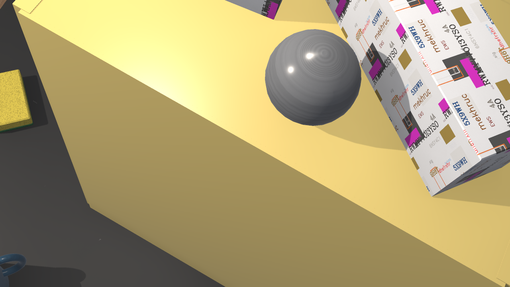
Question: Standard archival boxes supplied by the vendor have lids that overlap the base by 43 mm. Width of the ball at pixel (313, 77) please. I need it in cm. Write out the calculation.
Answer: Distance from the camera ≈ 40.8 cm
Endpoints: (268, 62), (358, 92)
Apparent span = √((358 - 268)² + (92 - 62)²) = 95 px
Focal length ≈ 610 px
Physical span = distance from the camera × apparent span / focal length = 40.8 × 95 / 610 = 6.4 cm
